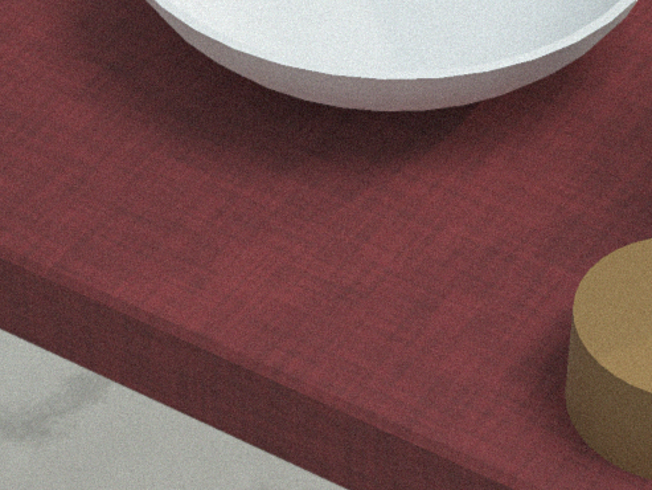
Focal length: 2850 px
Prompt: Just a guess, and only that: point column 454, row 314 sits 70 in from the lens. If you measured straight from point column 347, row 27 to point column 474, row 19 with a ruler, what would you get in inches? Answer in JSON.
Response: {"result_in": 1.4}

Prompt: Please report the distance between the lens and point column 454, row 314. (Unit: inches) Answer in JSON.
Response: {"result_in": 27.7}

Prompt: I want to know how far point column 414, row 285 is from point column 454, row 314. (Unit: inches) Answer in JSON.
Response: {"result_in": 0.6}

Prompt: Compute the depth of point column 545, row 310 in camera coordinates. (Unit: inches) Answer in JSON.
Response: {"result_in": 27.8}

